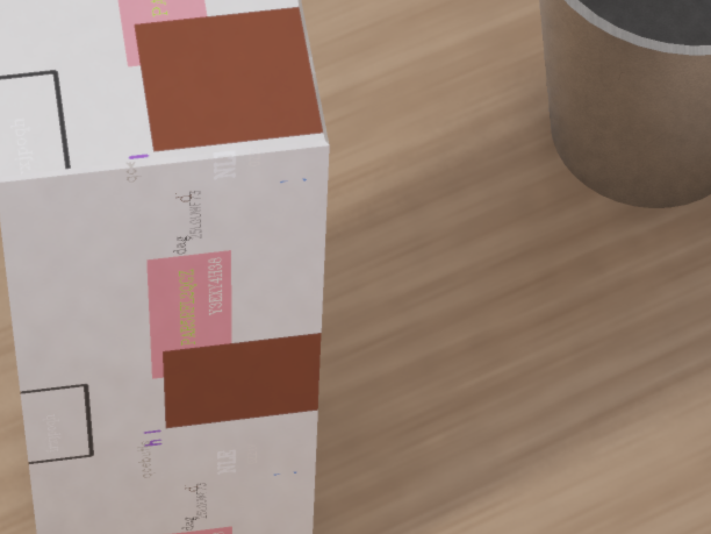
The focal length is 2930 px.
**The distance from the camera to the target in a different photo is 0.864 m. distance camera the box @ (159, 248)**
about 0.602 m

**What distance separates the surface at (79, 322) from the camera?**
about 0.62 m

